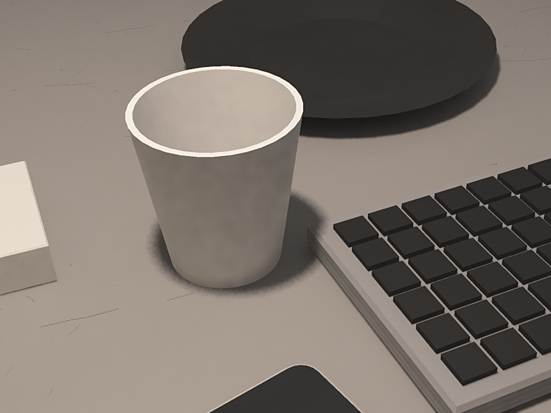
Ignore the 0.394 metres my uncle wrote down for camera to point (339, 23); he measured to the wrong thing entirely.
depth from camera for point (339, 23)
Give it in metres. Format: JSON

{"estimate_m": 0.636}

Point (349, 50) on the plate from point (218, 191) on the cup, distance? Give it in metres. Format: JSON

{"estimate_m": 0.261}

